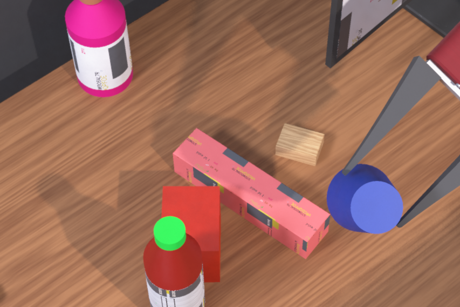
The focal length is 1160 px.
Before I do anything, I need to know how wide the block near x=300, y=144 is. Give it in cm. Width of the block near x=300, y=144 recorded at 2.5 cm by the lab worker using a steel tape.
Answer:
2.5
